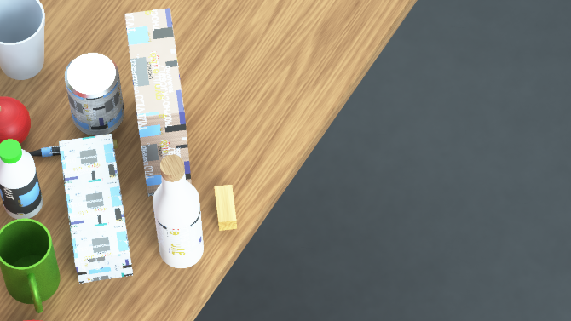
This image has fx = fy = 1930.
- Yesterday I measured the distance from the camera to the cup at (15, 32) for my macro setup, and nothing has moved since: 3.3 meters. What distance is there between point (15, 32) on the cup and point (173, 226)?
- roughly 0.53 meters
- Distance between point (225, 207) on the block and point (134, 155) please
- roughly 0.2 meters
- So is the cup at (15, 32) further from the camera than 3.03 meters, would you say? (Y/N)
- Y
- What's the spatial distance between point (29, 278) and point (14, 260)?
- roughly 0.13 meters
